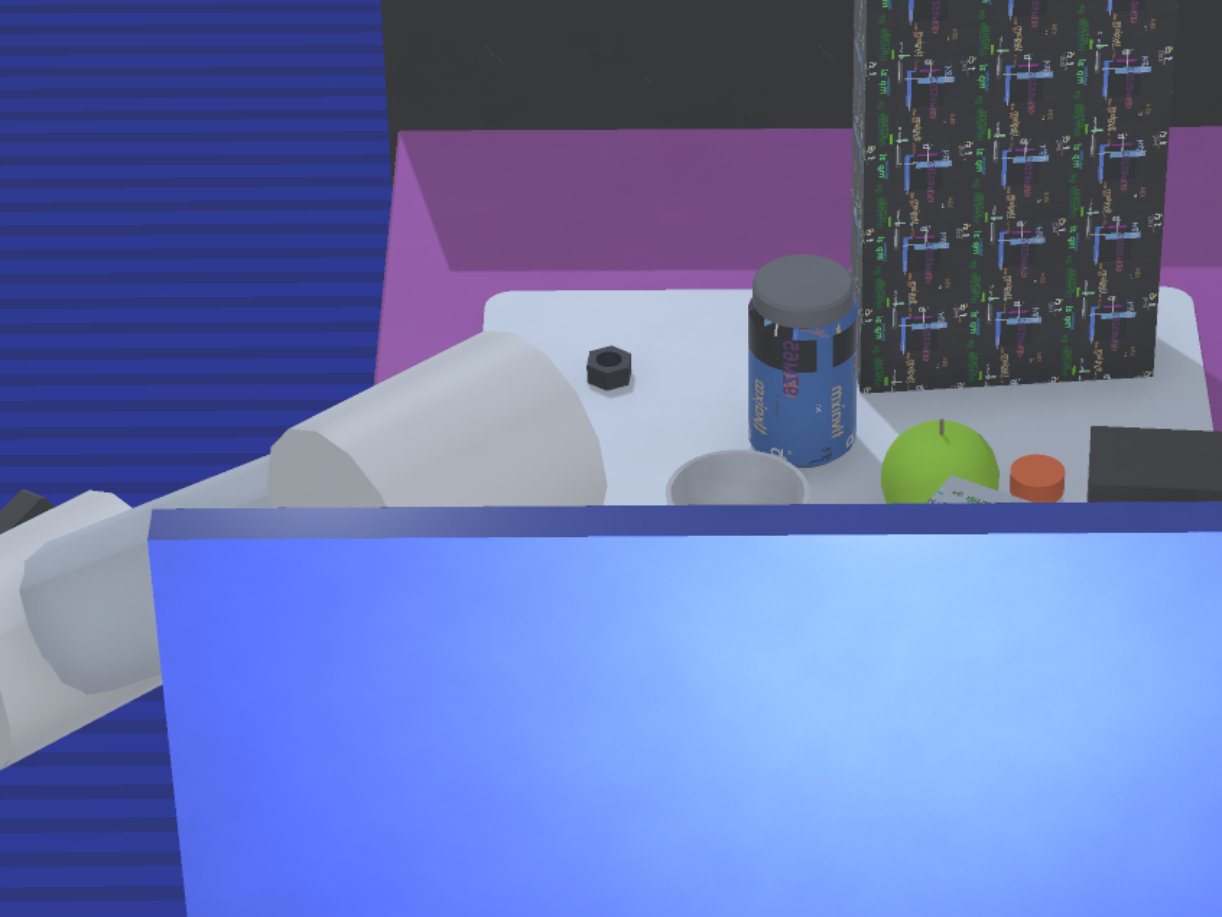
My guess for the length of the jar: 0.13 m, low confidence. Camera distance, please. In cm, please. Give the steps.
Physical size ~ 12.7 cm
Edges: (803, 254), (803, 467)
Size in the image = 467 - 254 = 213 px
Focal length ~ 4470 px
Distance from the camera = focal length * physical size / size in the image = 4470 * 12.7 / 213 = 266.5 cm
